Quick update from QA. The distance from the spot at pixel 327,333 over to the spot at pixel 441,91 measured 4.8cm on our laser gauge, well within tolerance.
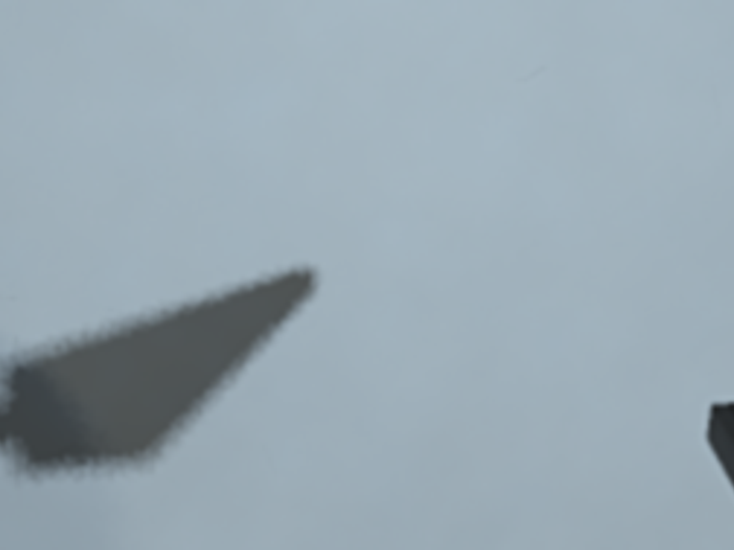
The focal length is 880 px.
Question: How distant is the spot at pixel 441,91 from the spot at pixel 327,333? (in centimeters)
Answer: 4.8

